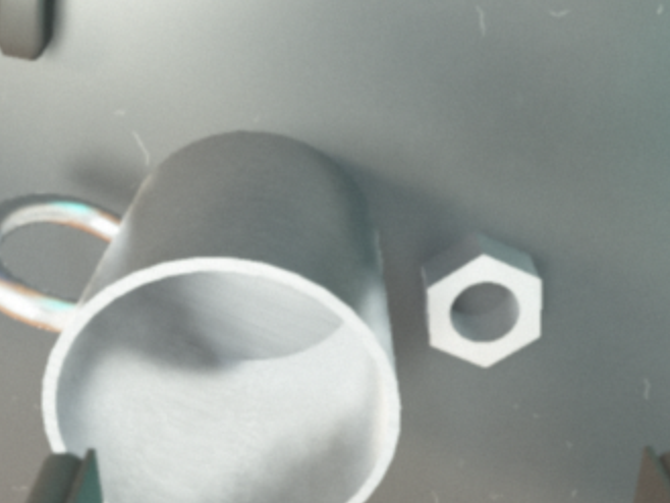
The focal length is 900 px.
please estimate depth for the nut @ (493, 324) 0.33 metres
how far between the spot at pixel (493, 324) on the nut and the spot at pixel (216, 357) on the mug 0.1 metres
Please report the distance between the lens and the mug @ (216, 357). 0.34 metres
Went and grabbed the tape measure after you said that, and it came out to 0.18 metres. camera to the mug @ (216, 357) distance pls 0.18 metres
